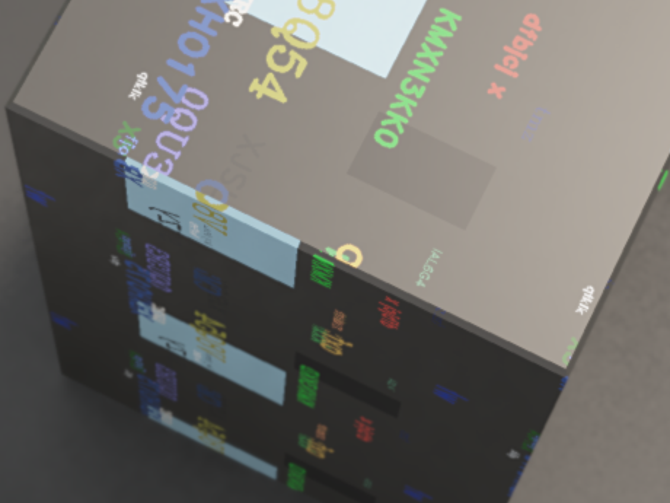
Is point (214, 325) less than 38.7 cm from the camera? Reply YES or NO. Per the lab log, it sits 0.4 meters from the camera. NO
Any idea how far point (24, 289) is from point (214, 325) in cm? 9.2
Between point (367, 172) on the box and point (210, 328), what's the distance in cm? 6.2
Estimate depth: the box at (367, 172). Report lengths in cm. 34.9
